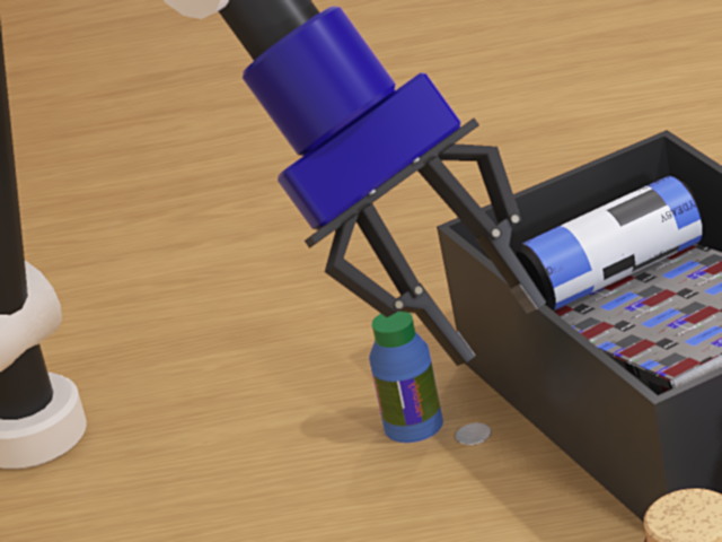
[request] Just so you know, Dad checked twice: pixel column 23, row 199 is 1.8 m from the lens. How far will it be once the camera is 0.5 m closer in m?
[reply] 1.3 m
